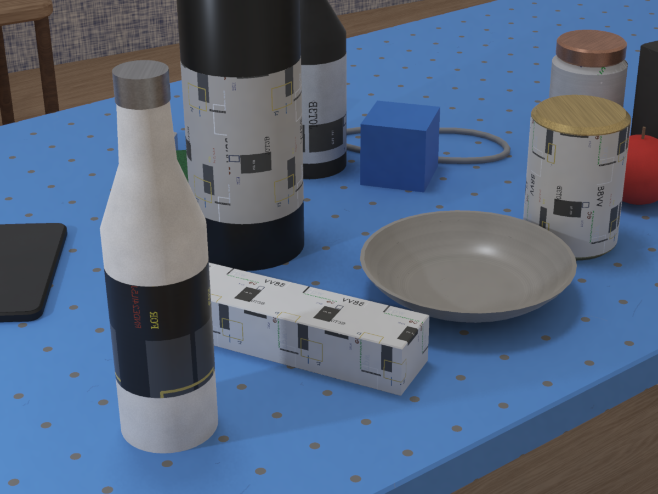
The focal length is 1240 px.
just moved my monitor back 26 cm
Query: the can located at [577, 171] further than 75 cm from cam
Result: yes
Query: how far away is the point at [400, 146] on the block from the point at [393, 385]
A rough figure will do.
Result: 31 cm
